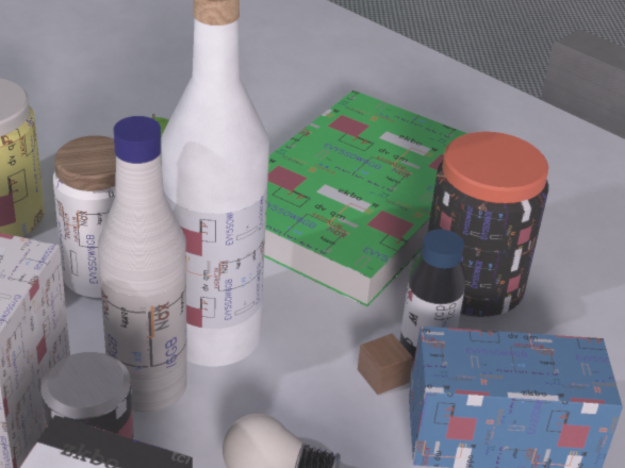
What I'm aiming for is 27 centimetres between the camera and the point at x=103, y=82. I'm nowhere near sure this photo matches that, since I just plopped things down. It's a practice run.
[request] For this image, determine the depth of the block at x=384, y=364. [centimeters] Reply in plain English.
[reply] It's roughly 81 centimetres from the lens.
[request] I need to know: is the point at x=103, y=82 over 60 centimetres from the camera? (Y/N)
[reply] Y
